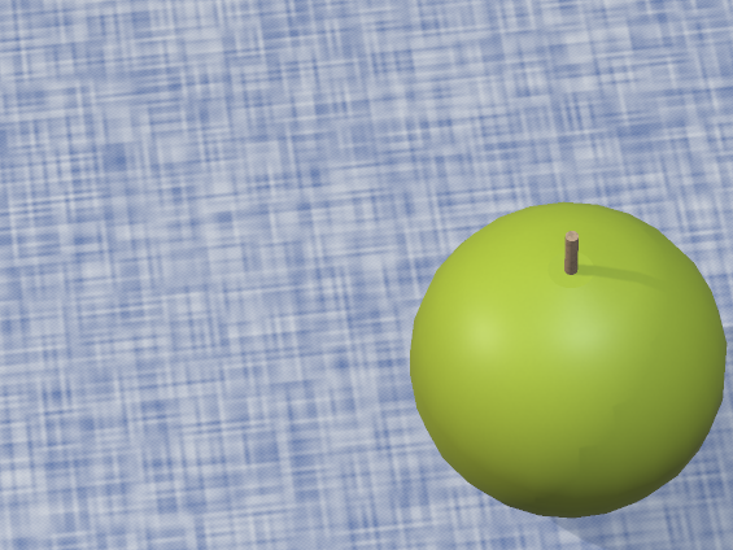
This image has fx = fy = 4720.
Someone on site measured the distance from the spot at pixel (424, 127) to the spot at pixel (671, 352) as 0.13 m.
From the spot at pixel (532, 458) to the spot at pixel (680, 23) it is 0.165 m.
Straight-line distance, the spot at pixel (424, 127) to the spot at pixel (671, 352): 0.13 m.
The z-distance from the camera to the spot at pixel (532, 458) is 0.995 m.
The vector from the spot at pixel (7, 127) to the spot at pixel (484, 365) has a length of 0.165 m.
